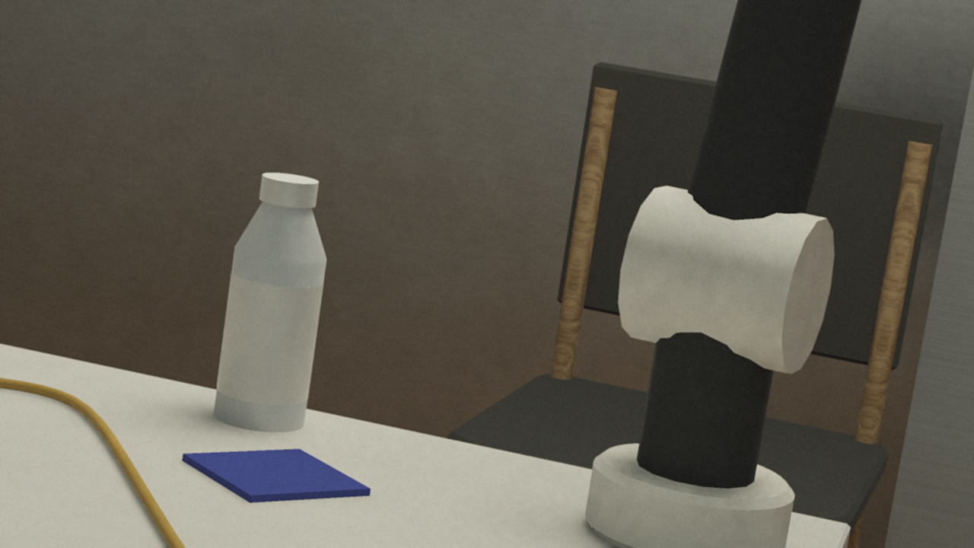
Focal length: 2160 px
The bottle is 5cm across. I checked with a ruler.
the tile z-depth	109.5cm
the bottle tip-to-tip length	14.2cm
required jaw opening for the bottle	5cm
